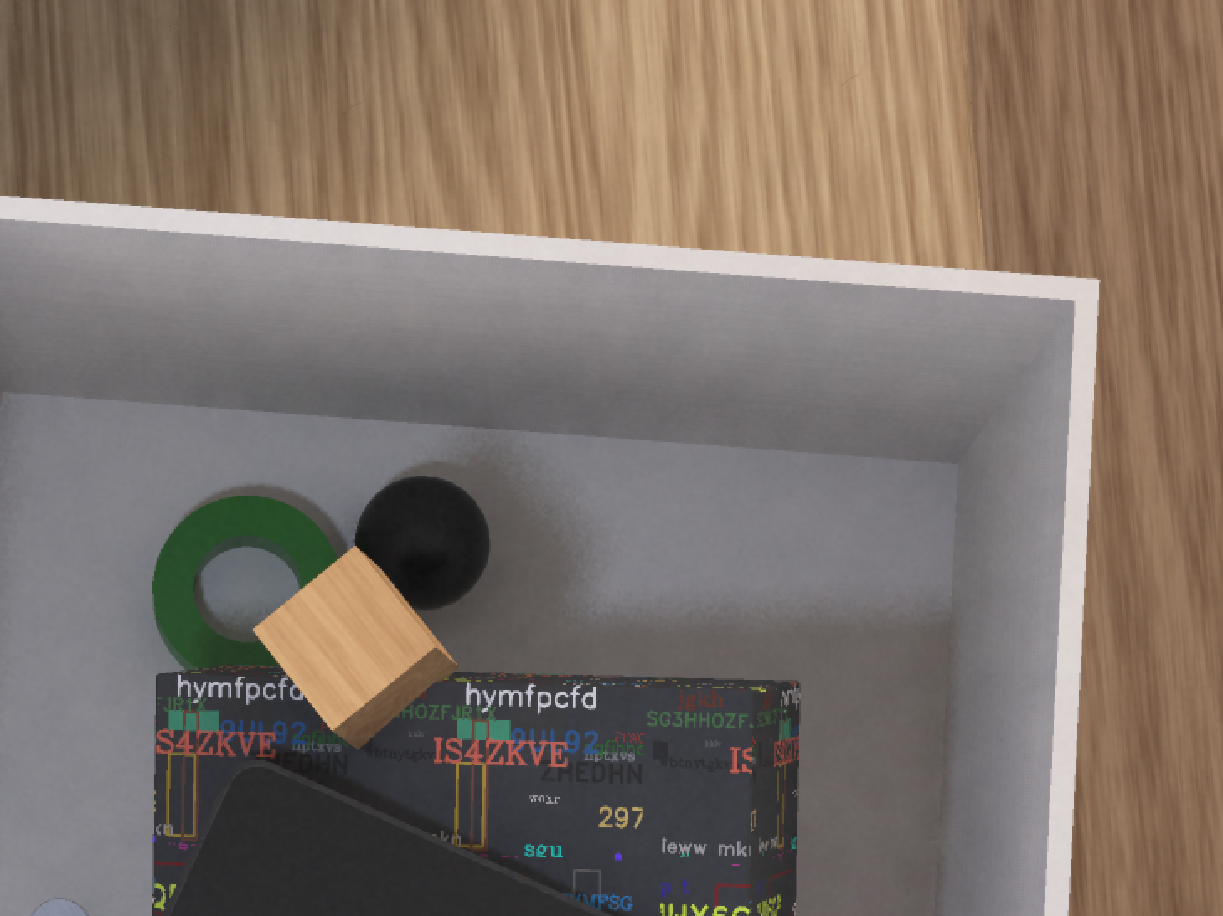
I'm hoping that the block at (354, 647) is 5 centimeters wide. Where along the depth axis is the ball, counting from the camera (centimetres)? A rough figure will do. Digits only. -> 157
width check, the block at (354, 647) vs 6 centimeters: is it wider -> no
